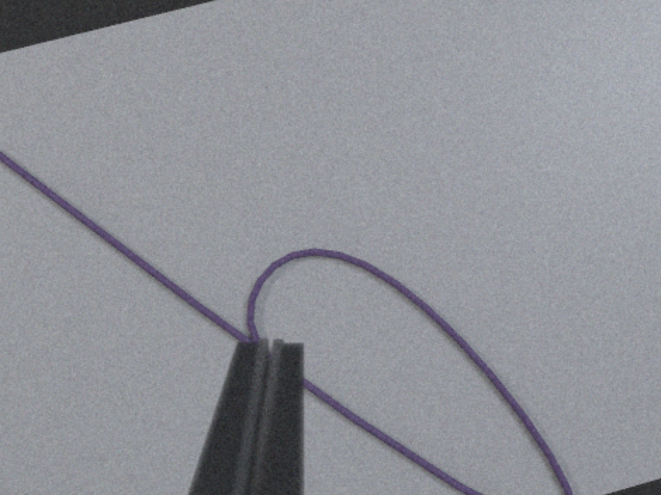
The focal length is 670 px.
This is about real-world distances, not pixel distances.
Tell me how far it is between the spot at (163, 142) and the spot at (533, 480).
21.2 cm
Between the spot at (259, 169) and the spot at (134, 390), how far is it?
10.7 cm
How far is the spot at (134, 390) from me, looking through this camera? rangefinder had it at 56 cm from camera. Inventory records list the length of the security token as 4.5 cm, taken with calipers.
56 cm
